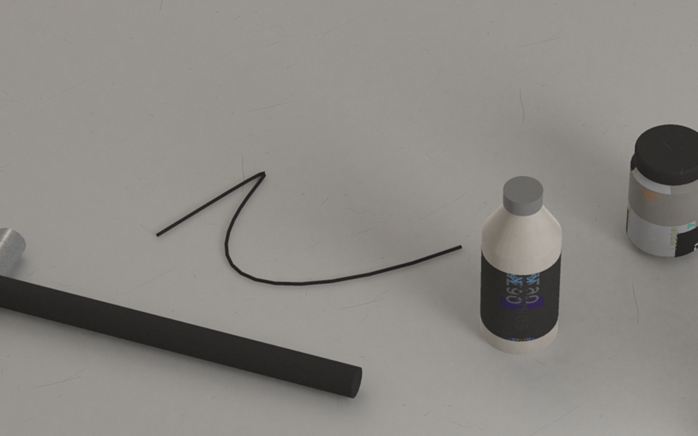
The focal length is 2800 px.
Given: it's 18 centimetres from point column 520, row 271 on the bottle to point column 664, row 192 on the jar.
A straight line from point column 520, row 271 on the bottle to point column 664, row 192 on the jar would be 18 centimetres long.
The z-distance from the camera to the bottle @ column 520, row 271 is 245 centimetres.
